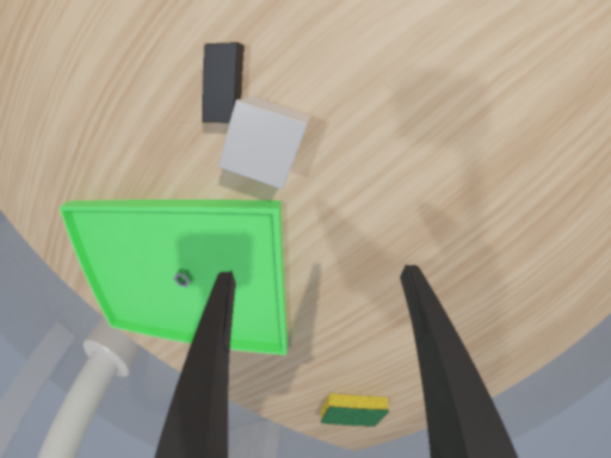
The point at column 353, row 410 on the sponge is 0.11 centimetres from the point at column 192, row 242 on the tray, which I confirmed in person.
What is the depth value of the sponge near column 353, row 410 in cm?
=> 33.2 centimetres
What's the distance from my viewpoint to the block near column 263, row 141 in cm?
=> 15.9 centimetres
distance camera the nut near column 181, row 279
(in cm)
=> 26.3 centimetres
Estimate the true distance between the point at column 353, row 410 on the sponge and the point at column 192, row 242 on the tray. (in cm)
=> That 0.11 centimetres doesn't fit this picture. I'd estimate 30 centimetres.
